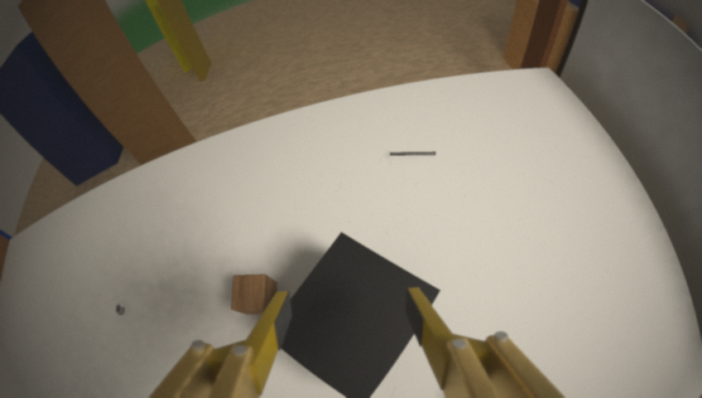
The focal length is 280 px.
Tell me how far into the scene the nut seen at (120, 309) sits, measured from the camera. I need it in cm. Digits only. 24
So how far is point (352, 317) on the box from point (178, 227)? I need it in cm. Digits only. 25.6
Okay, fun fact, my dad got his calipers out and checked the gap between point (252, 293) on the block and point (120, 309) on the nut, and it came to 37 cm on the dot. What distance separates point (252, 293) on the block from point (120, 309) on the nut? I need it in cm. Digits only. 37
